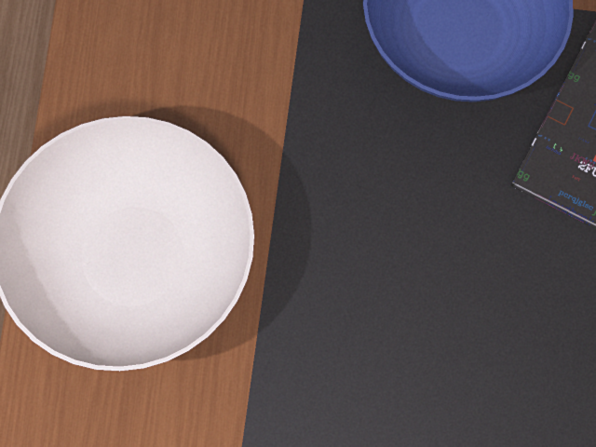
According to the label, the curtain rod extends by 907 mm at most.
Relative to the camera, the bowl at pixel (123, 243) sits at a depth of 784 mm.
